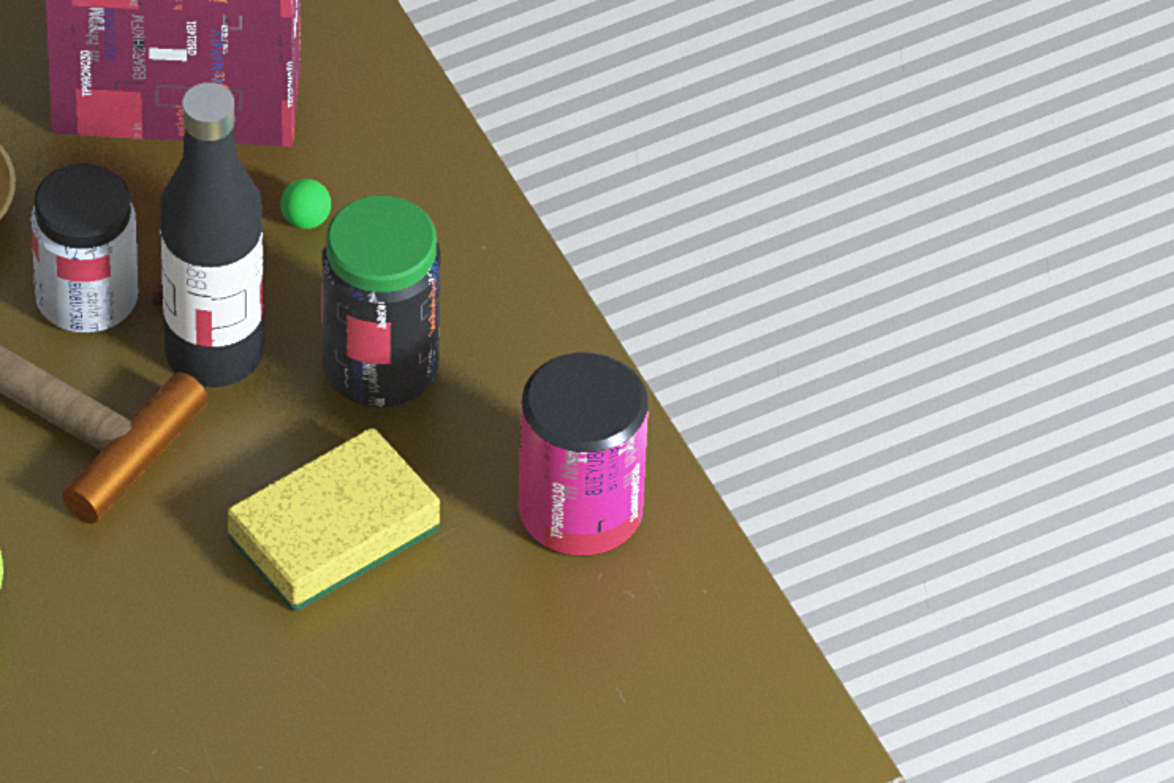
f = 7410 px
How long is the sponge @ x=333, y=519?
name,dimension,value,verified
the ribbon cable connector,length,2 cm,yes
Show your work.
Distance from the camera: about 439.0 cm
Edges: (253, 565), (413, 473)
Apparent span = sqrt((413 - 253)^2 + (565 - 473)^2) = 185 px
True span = distance from the camera * apparent span / focal length = 439.0 * 185 / 7410 = 11.0 cm
